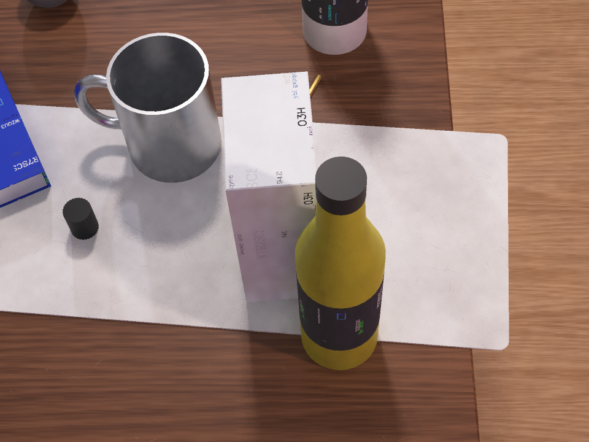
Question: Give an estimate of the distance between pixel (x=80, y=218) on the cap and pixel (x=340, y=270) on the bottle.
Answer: 268mm or so.

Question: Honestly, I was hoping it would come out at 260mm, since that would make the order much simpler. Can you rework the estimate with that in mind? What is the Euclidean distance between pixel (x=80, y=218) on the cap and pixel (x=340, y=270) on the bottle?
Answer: It's about 268mm.

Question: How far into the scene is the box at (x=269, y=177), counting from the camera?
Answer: About 636mm.

